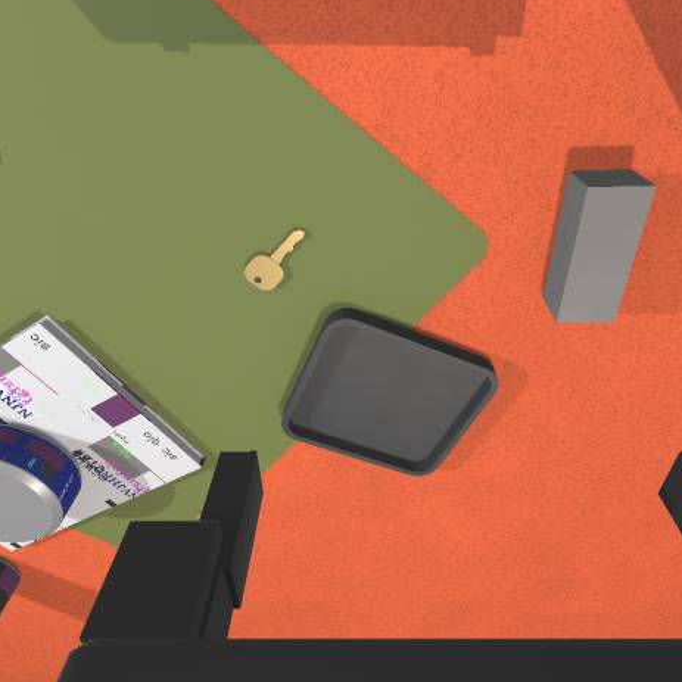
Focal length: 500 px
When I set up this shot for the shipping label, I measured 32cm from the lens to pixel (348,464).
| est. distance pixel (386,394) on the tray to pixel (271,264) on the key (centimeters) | 10 |
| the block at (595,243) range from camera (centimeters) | 20 |
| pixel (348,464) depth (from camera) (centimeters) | 32 |
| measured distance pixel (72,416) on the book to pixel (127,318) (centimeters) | 8 |
